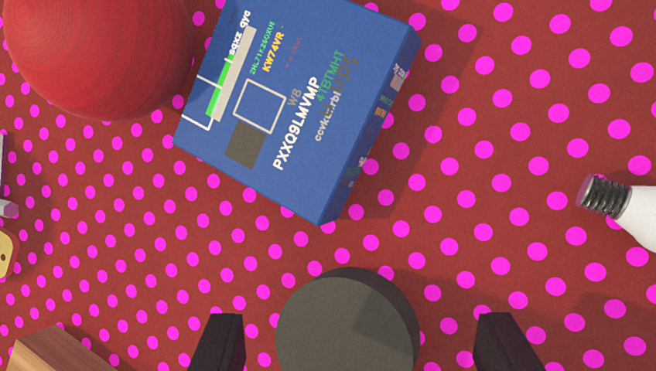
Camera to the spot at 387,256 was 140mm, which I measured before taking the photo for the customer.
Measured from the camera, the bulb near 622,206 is 108mm away.
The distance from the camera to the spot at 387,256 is 140mm.
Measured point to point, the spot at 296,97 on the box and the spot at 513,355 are 83mm apart.
